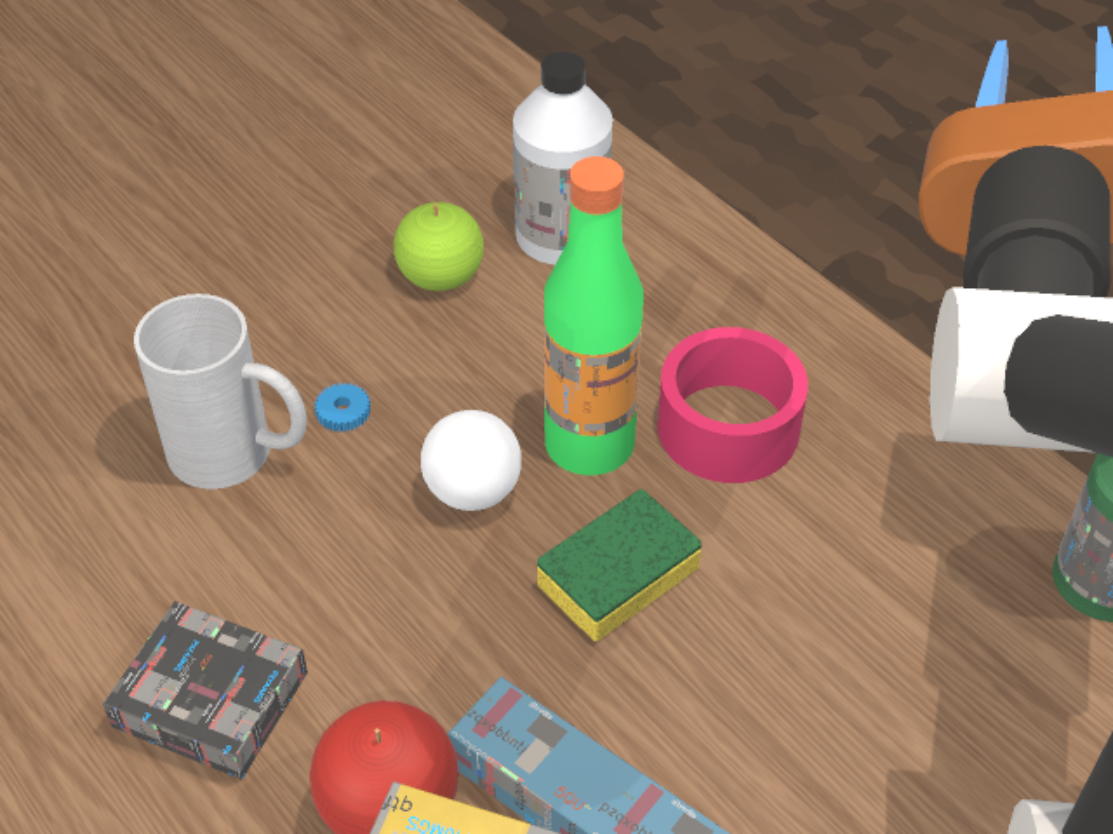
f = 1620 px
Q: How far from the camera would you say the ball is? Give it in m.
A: 0.995 m.
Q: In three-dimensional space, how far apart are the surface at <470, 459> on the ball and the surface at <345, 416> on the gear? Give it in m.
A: 0.127 m.
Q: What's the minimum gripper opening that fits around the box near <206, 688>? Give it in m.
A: 0.09 m.
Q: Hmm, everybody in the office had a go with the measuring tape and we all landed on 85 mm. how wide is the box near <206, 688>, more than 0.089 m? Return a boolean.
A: False
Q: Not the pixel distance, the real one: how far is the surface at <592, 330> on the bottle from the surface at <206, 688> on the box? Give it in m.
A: 0.286 m.
